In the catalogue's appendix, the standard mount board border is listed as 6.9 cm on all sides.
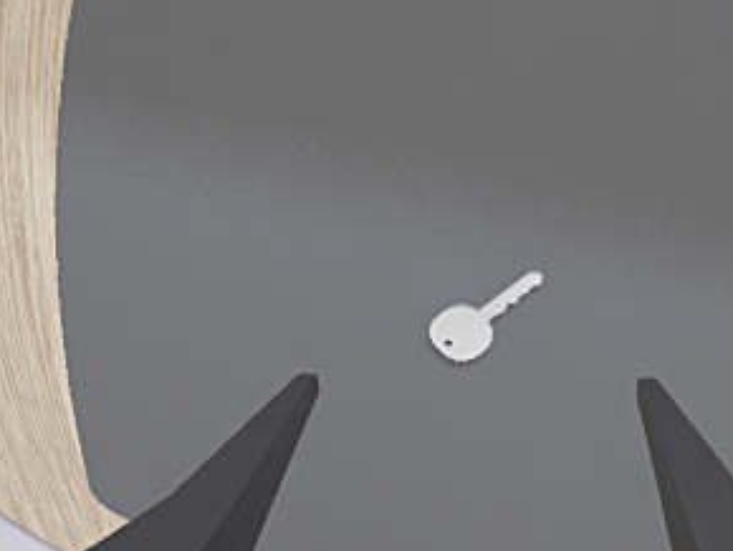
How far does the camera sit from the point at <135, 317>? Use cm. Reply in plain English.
The point at <135, 317> is at a depth of 29.9 cm.
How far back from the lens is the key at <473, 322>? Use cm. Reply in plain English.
The z-distance from the camera to the key at <473, 322> is 24.2 cm.
